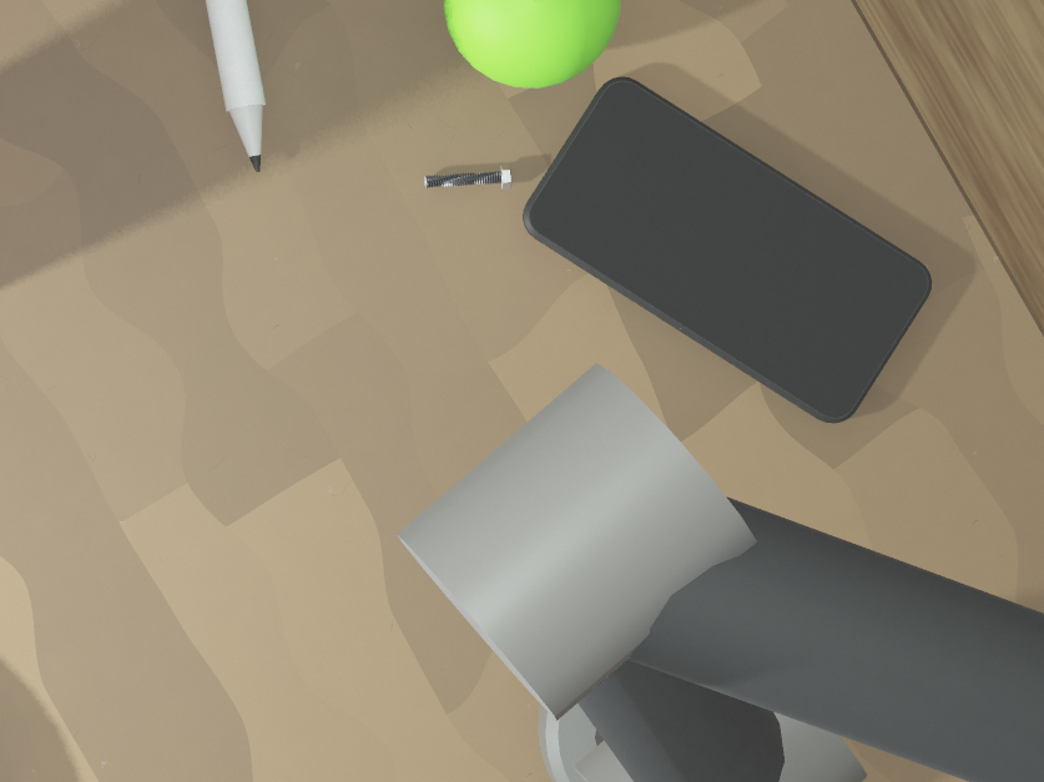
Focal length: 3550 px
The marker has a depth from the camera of 1.29 metres.
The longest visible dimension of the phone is 0.14 metres.
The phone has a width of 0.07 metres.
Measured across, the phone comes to 0.07 metres.
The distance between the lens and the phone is 1.33 metres.
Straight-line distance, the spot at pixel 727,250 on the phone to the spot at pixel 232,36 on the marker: 0.2 metres.
